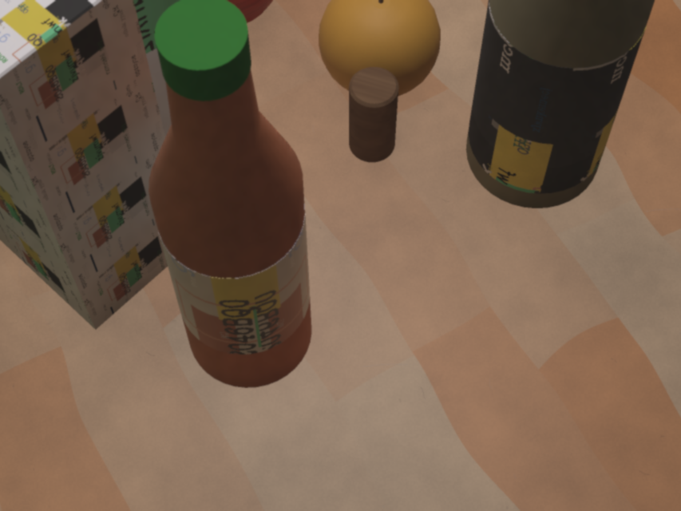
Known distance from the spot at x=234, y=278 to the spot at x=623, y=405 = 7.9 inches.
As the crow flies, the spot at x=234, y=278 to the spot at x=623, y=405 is 7.9 inches.
